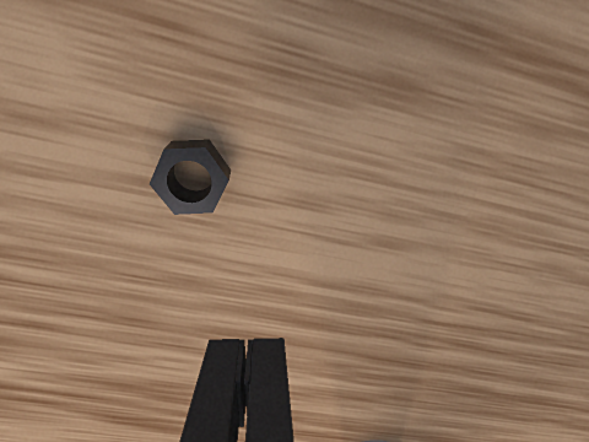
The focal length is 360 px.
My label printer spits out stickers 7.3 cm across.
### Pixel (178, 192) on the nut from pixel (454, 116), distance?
17.2 cm

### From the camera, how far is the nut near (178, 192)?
21.2 cm

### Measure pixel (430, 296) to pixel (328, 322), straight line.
8 cm

